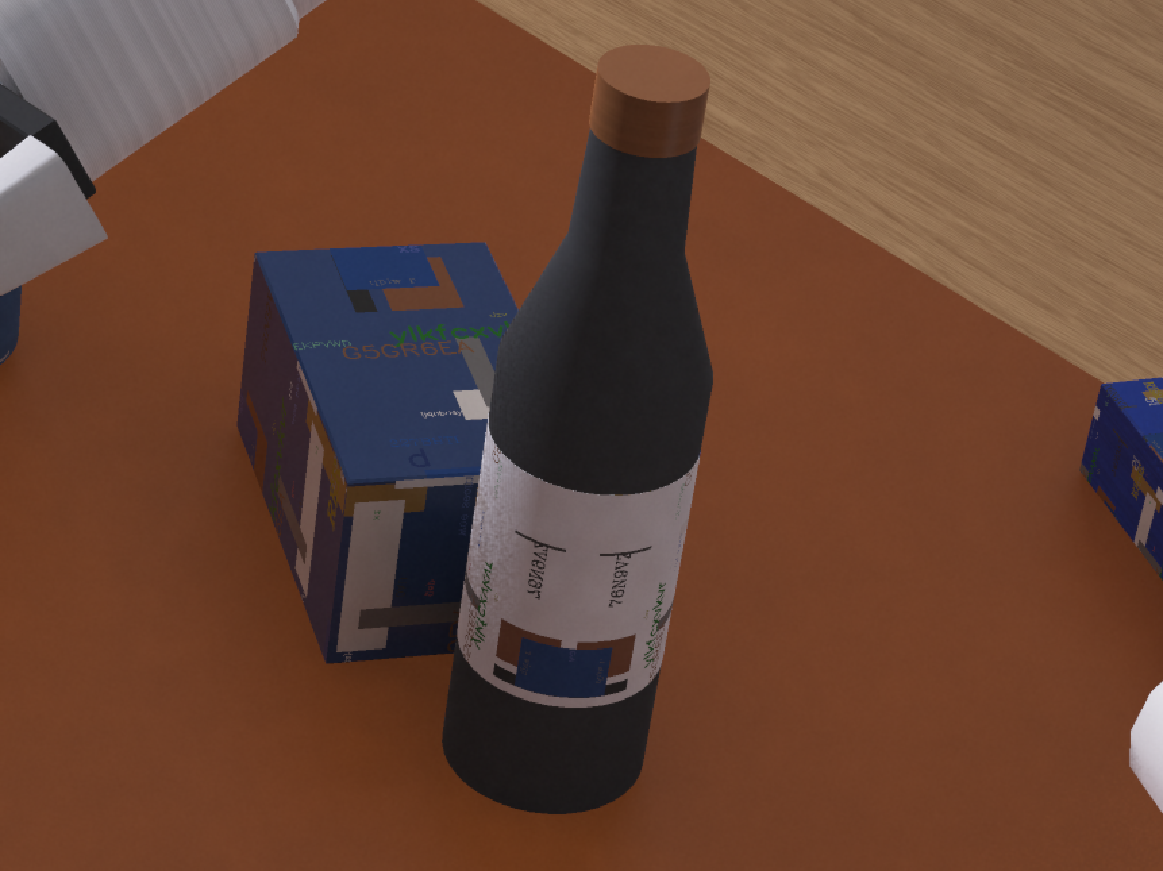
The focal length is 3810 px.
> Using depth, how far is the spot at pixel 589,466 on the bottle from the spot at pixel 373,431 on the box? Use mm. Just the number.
116
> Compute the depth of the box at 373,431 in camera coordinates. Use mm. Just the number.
1129
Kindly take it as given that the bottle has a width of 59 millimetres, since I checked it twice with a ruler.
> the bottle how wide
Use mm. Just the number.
59
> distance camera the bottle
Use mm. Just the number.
1042
